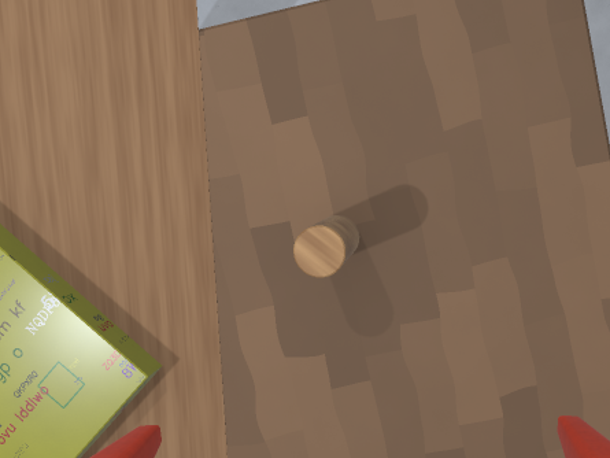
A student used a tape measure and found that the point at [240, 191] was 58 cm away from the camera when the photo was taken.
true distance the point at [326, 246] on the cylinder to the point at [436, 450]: 22 cm.
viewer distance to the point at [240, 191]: 58 cm.
